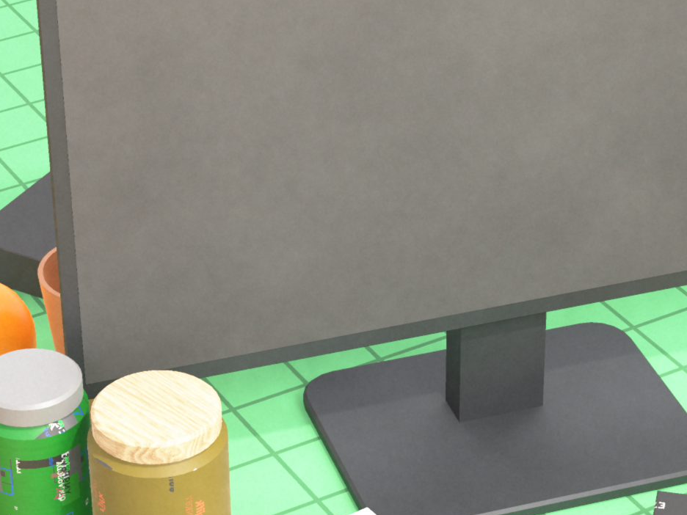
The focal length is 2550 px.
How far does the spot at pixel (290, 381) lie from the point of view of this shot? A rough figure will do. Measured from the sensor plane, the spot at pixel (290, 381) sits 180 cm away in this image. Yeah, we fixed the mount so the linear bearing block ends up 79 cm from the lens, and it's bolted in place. 180 cm
